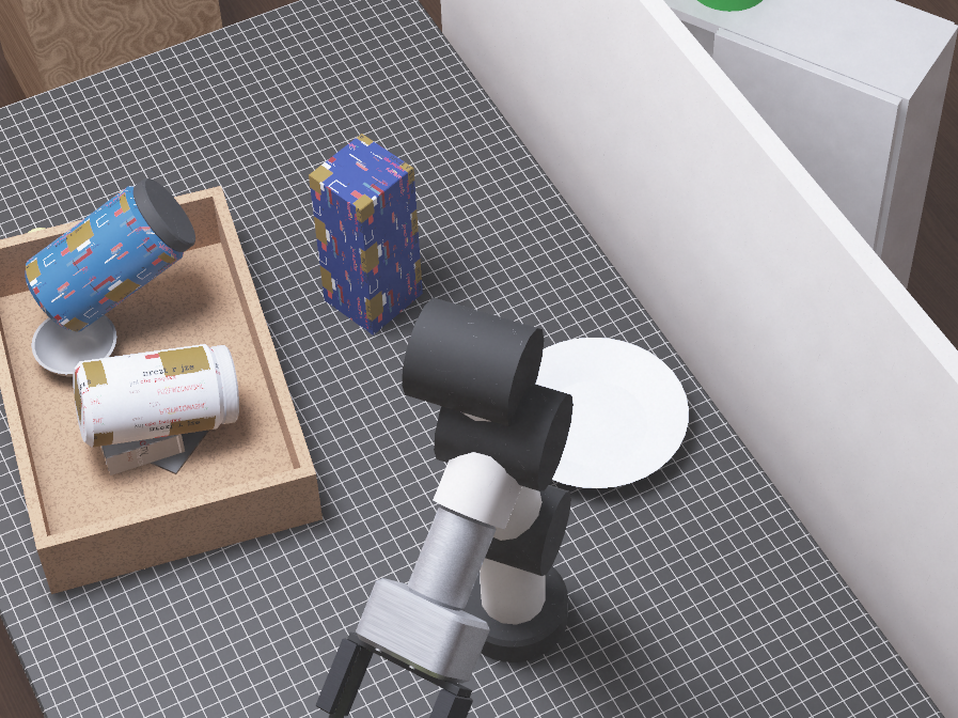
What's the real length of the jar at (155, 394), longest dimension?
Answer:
0.15m
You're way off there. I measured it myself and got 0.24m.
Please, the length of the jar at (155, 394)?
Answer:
0.24m
